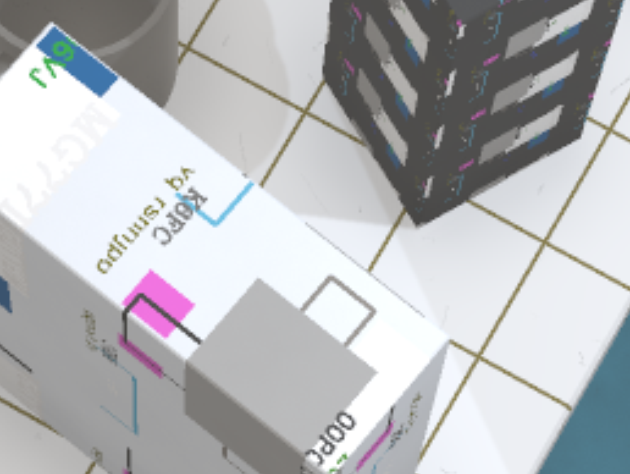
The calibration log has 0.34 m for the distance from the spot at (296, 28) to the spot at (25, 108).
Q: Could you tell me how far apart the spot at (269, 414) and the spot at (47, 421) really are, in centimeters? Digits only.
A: 30.3
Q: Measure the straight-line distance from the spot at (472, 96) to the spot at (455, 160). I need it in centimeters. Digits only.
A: 8.2
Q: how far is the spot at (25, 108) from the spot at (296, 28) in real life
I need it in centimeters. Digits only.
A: 34
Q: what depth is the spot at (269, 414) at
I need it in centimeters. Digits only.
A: 147.3
